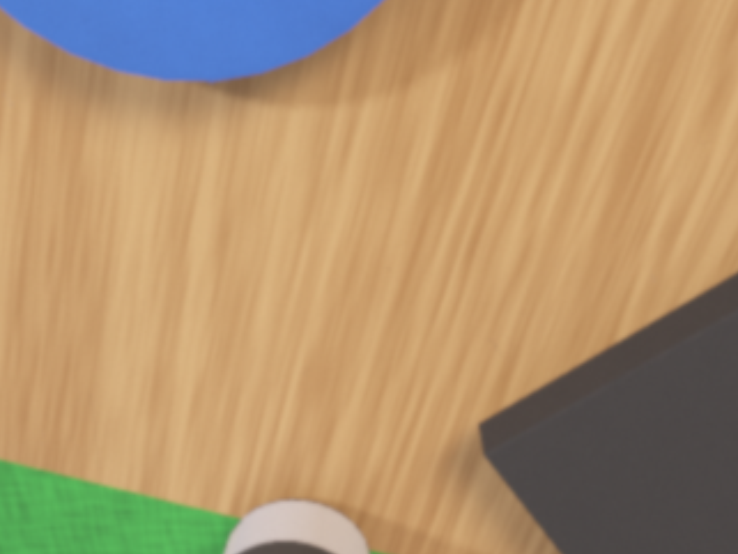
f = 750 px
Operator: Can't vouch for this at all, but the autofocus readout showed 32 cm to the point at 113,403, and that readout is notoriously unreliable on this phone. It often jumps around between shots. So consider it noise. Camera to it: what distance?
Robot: 26.2 cm
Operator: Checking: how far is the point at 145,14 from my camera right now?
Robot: 20.4 cm
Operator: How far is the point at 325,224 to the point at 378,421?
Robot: 7.3 cm
